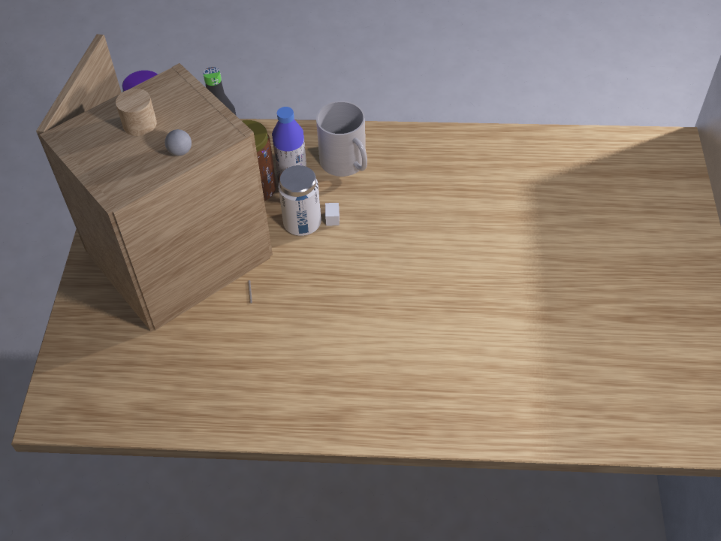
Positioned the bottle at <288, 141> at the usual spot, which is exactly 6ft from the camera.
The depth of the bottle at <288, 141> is 6ft.
